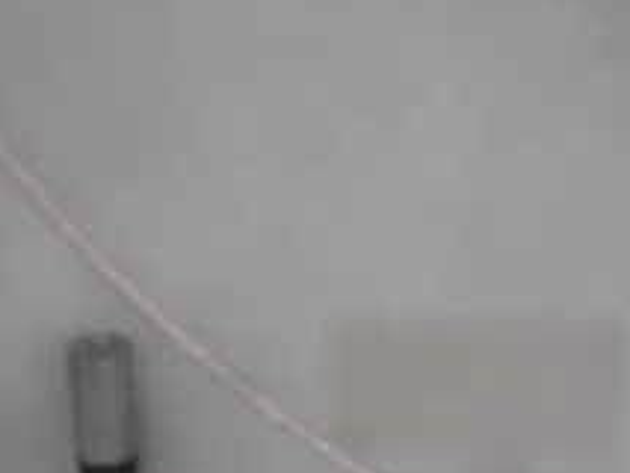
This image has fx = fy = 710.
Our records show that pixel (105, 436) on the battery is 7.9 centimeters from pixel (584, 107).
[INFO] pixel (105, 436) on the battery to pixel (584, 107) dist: 7.9 centimeters.
